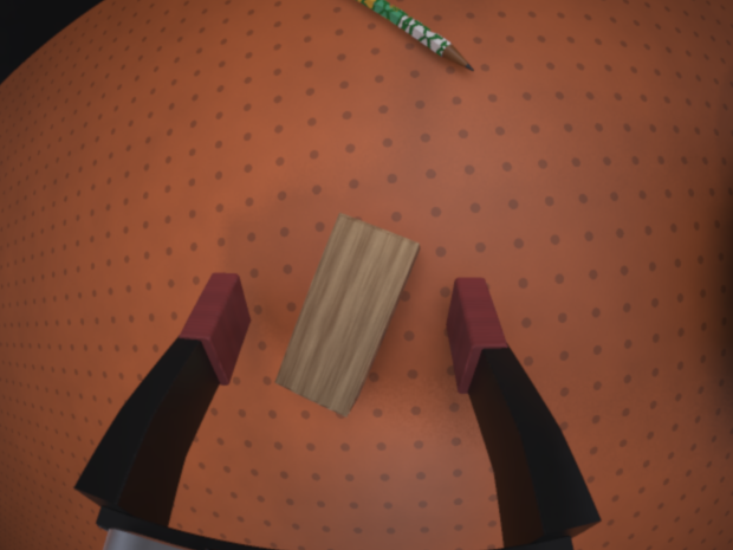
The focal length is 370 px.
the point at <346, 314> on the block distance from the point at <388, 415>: 5.4 centimetres
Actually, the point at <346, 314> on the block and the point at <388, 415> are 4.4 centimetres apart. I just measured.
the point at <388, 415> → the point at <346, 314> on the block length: 4.4 centimetres
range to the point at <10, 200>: 16.2 centimetres
